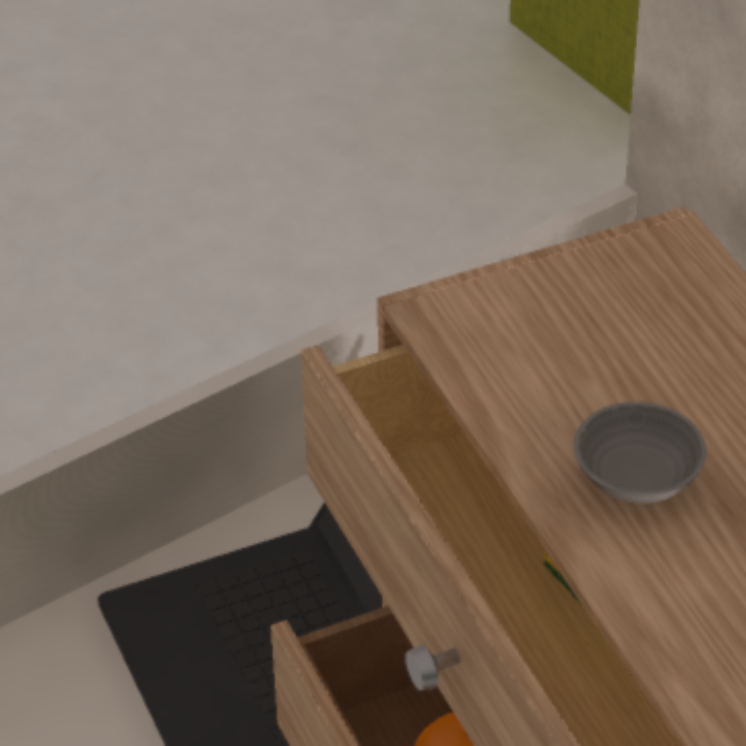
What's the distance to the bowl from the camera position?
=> The camera is separated from the bowl by 1.42 m.
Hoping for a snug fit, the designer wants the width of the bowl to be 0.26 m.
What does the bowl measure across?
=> The width of the bowl is 0.07 m.
